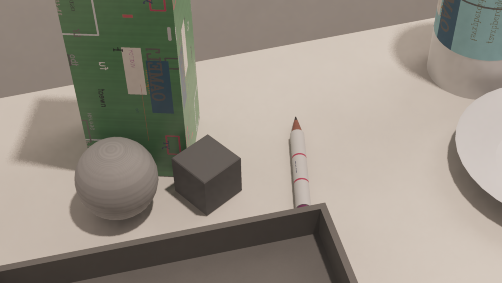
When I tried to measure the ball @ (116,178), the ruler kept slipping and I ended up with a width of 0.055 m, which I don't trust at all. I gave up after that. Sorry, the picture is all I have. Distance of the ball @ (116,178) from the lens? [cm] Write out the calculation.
True span ≈ 5.5 cm
Opposite edges: (74, 184), (157, 172)
Span in pixels = √((157 - 74)² + (184 - 172)²) = 84 px
Focal length ≈ 800 px
Depth = focal length × true span / span in pixels = 800 × 5.5 / 84 = 52.4 cm
